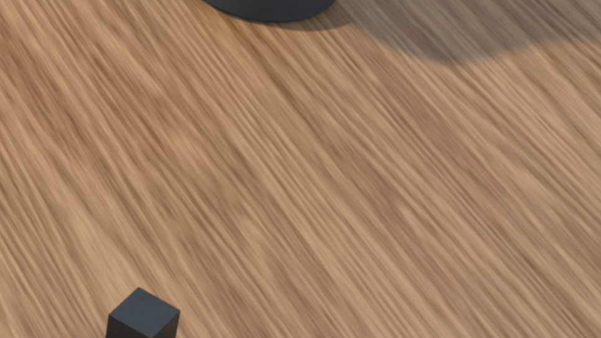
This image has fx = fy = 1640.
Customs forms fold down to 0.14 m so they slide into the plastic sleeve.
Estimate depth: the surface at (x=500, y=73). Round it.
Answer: It's roughly 1.3 m from the lens.
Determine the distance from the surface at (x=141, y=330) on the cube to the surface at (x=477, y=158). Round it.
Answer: Roughly 0.34 m in a straight line.
